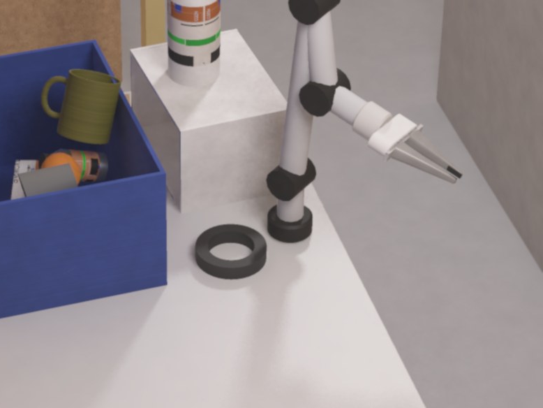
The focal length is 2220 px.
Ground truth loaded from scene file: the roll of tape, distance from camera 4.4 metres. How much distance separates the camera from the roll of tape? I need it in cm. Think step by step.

Depth ≈ 440.0 cm, as given
There's nothing to calculate: the depth is 440.0 cm.
